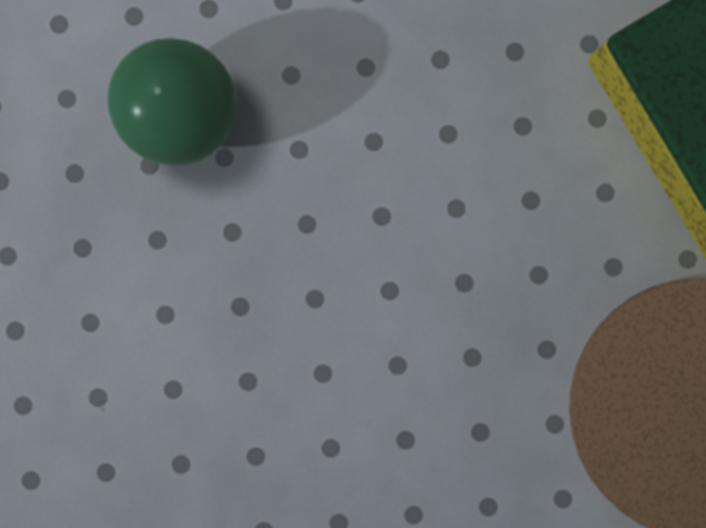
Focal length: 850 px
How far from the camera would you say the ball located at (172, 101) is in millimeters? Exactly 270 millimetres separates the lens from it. 270 millimetres.
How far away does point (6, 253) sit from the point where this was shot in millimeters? 315 millimetres.
